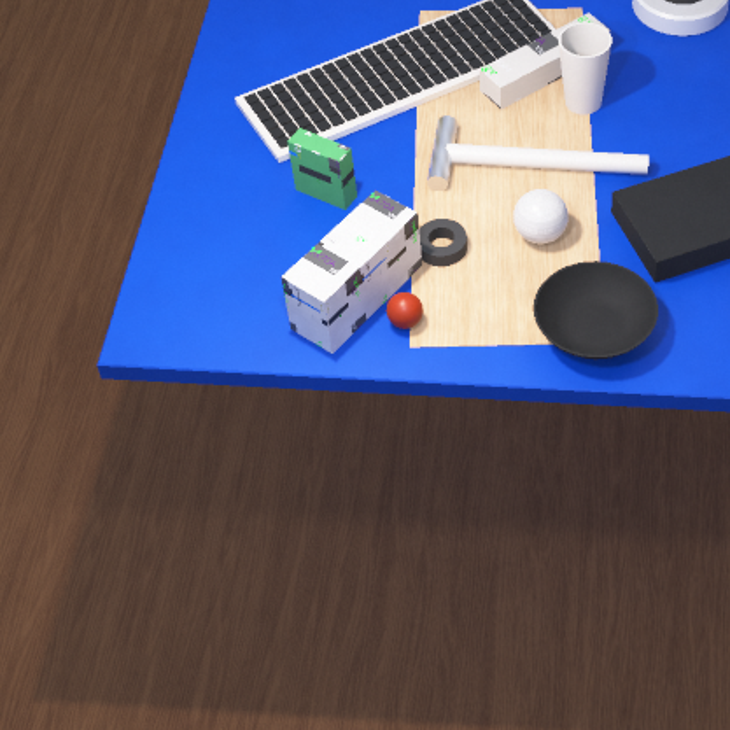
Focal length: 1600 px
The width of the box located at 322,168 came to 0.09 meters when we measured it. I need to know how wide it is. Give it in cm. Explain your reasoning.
Actual span = 9.0 cm (from the question)
So the width is 9.0 cm.
